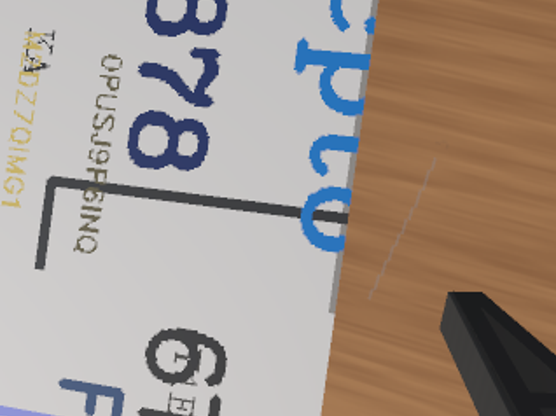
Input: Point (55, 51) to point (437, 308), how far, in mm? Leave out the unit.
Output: 73
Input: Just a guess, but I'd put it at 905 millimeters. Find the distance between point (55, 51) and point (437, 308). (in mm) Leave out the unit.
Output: 73
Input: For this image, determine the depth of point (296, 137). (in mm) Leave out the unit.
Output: 117
